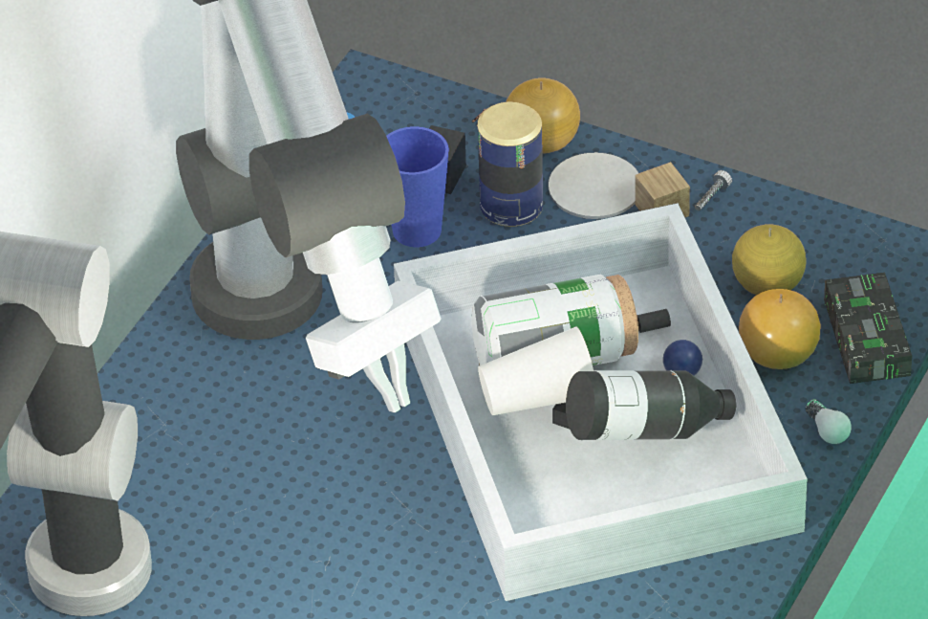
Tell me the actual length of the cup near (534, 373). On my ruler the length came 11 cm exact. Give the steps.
Actual span = 11.0 cm (from the question)
There's nothing to calculate: the length is 11.0 cm.
